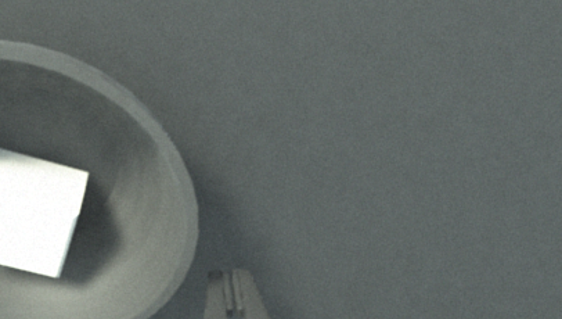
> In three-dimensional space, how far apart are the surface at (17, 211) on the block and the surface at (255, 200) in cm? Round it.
About 8cm
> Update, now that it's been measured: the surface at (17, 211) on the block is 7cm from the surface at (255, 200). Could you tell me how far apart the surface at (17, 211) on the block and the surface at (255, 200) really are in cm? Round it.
7cm
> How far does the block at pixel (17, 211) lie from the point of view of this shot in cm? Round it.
About 11cm
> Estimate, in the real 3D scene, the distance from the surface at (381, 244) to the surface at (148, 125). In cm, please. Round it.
About 10cm
